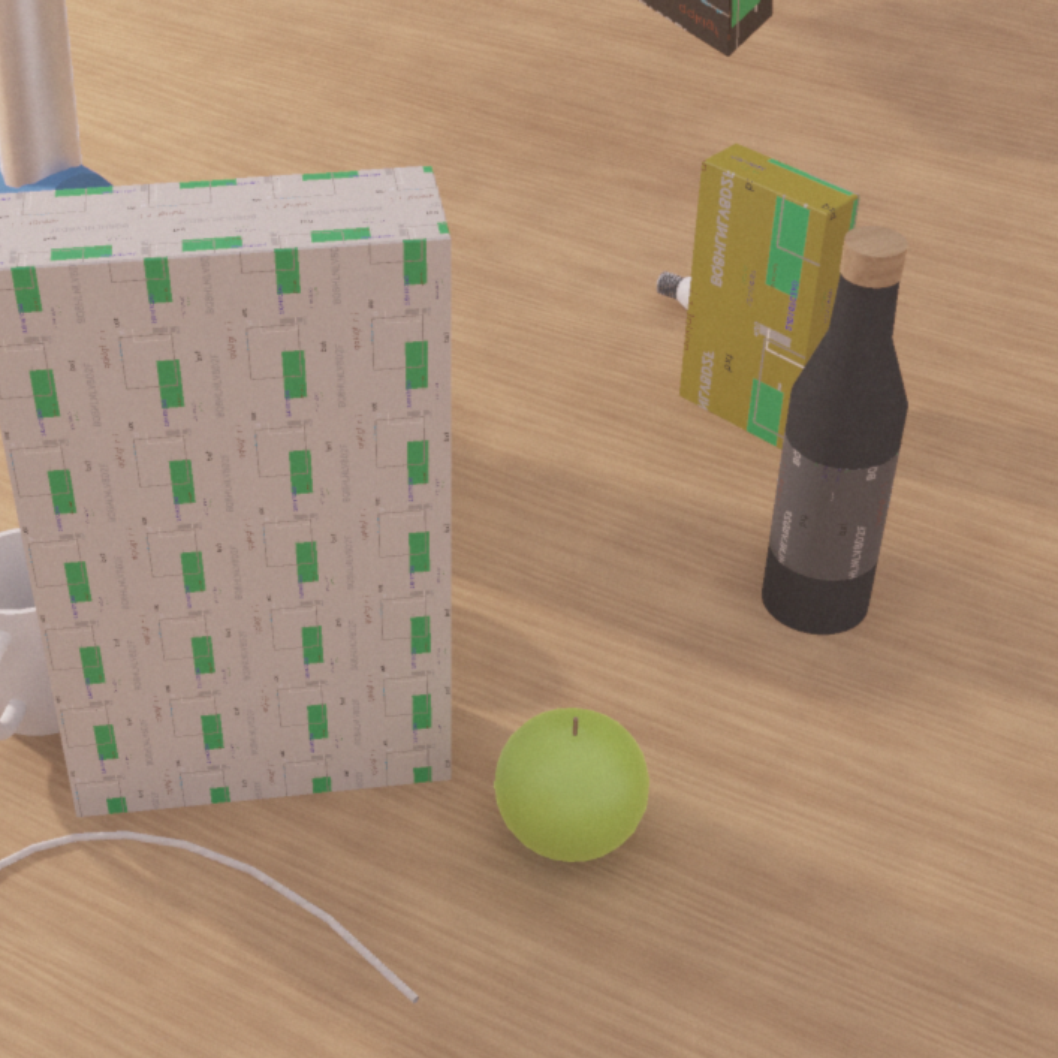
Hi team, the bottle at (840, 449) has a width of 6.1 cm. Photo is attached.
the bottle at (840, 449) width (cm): 6.1
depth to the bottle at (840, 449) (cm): 95.4
